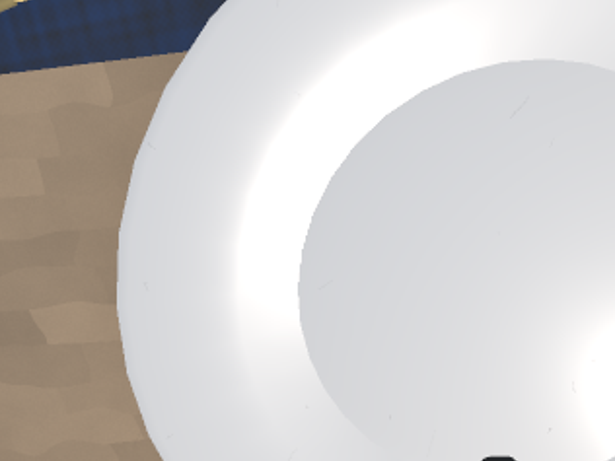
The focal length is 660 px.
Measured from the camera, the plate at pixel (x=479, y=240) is 190 millimeters away.
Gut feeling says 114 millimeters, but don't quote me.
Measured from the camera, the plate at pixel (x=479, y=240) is 190 millimeters away.
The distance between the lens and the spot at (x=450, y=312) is 196 millimeters.
